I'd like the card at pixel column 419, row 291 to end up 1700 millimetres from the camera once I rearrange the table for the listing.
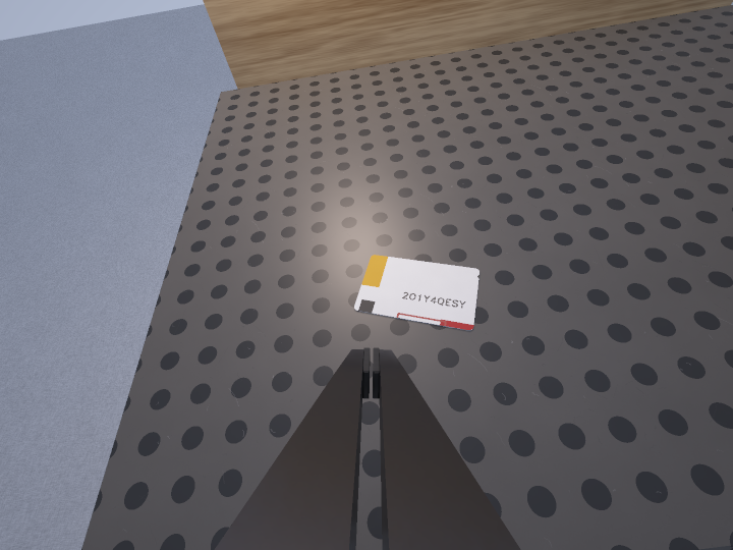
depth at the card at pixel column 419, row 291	267 millimetres
